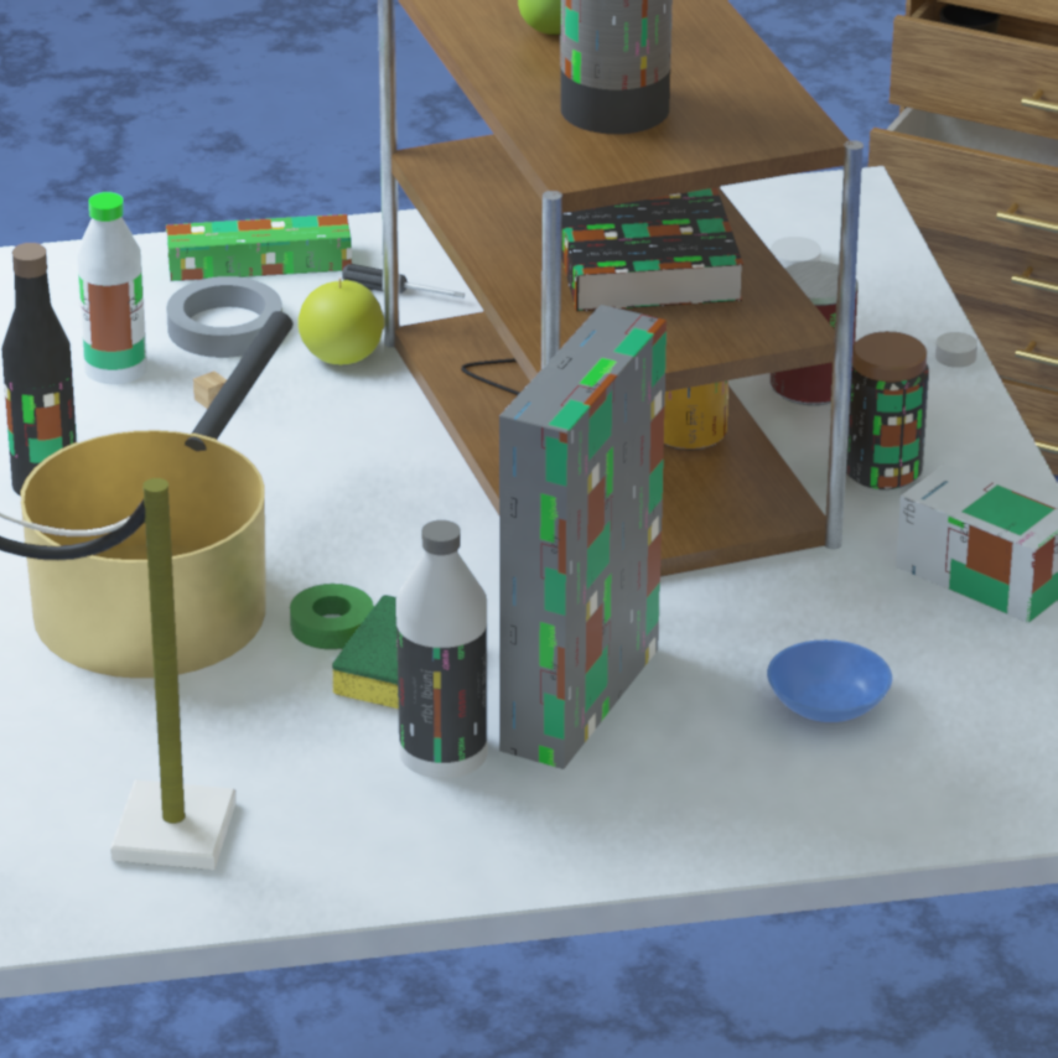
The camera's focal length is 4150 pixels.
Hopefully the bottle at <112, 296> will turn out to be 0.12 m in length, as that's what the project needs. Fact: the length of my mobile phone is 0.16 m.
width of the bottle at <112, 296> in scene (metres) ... 0.06
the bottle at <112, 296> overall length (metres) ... 0.18
